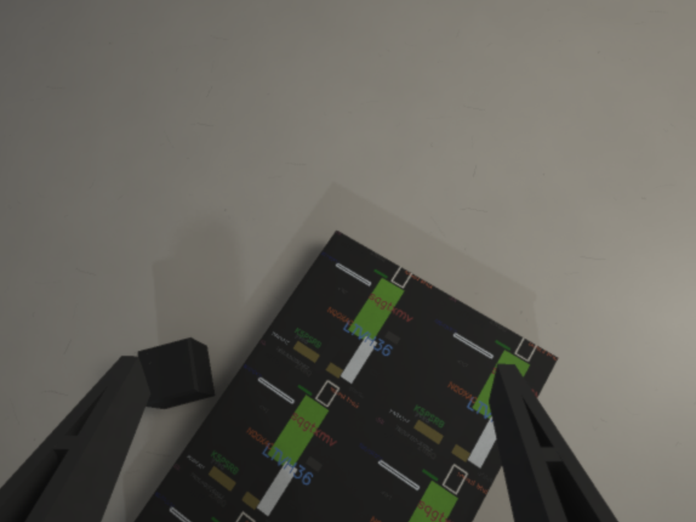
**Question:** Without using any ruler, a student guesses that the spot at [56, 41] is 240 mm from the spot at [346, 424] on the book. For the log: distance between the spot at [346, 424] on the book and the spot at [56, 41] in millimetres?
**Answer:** 312

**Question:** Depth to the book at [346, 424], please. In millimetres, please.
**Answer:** 231

